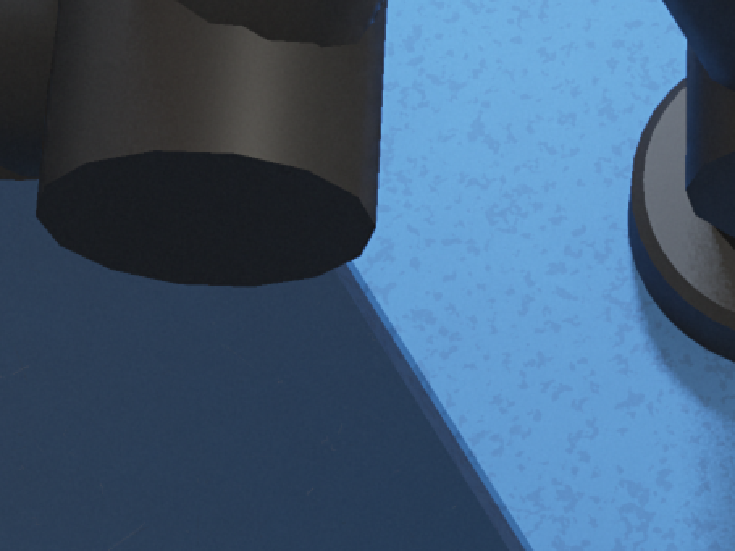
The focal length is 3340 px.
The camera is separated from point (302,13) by 80 cm.
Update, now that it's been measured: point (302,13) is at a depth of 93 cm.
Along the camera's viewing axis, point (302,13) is 93 cm out.
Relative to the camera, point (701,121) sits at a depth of 116 cm.
